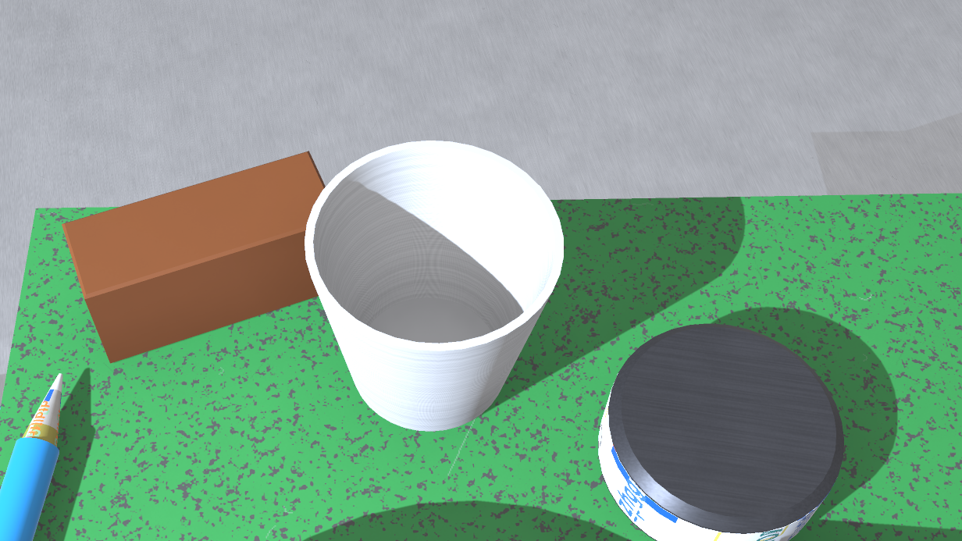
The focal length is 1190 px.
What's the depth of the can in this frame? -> I'd estimate 42.5 centimetres.
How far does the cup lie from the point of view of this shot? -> The cup sits about 48.3 centimetres away.
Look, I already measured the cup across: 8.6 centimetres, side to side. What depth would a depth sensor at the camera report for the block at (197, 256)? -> That's 44.8 centimetres.
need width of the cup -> You said it's 8.6 centimetres.
